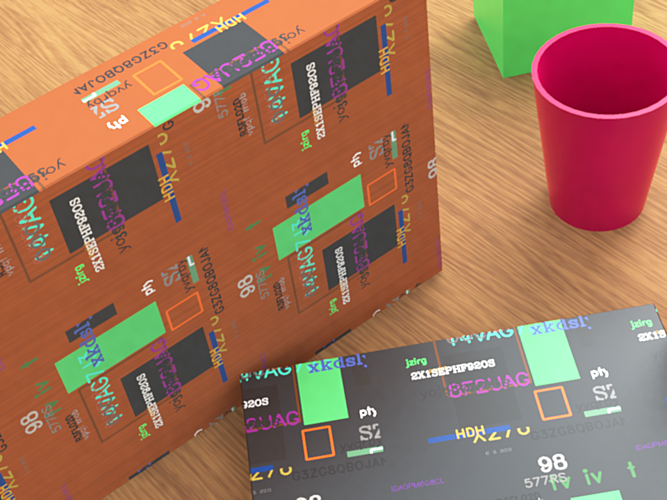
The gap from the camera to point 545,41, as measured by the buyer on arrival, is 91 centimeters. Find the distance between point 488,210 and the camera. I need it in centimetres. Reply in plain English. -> 83.9 centimeters from the camera.
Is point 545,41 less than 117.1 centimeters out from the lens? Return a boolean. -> true
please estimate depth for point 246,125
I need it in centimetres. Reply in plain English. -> 61 centimeters.
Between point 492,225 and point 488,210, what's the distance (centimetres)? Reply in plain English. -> 1.4 centimeters
